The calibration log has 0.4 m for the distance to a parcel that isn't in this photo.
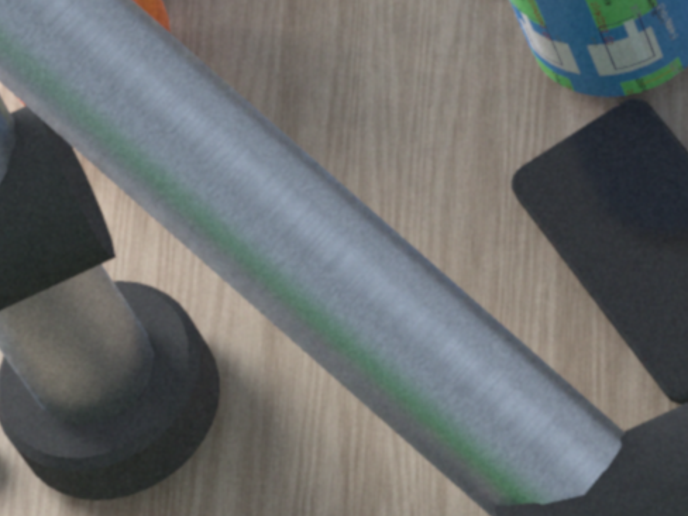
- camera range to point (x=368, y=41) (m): 1.71
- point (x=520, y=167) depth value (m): 1.64
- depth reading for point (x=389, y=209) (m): 1.65
